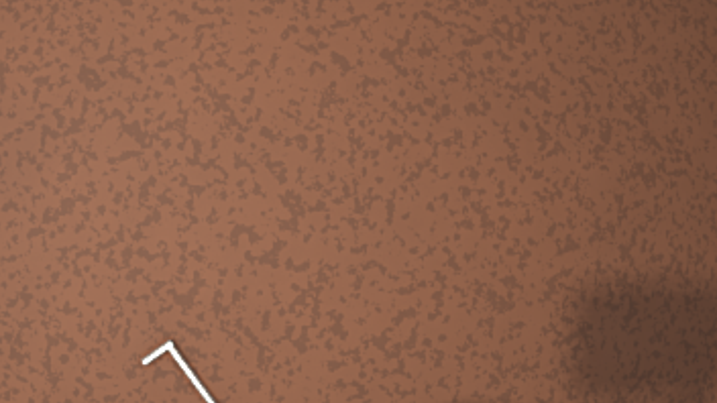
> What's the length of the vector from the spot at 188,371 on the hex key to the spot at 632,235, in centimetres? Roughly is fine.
27 centimeters.
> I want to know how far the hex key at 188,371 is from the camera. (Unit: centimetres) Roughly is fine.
28 centimeters.
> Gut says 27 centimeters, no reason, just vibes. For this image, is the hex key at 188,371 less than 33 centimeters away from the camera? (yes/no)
Yes.
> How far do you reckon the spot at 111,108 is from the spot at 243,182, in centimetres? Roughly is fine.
8 centimeters.
